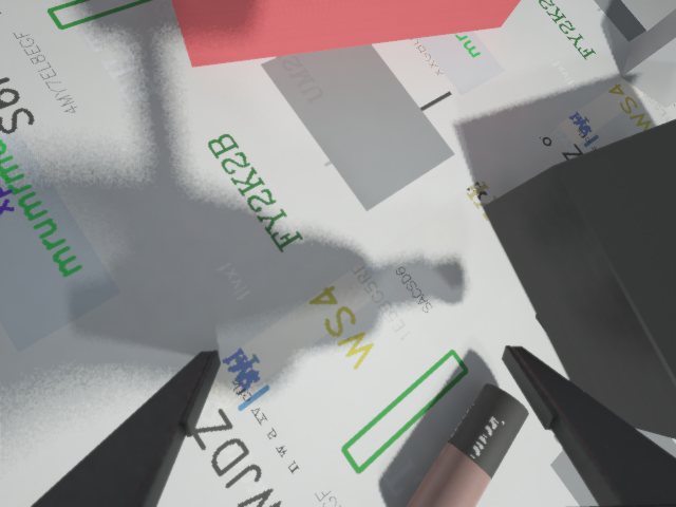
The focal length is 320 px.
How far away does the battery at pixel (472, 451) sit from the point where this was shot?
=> I'd estimate 12 centimeters.
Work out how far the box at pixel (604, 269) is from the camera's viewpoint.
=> I'd estimate 11.8 centimeters.
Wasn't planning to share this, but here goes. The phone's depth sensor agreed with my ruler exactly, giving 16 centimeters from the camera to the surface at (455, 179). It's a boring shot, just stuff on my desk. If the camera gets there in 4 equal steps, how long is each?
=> That would be 4 centimeters.
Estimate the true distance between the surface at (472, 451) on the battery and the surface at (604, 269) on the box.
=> Straight line: 8 centimeters.
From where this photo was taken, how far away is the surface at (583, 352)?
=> 13.5 centimeters from the camera.
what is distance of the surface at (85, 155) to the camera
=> 12.9 centimeters.
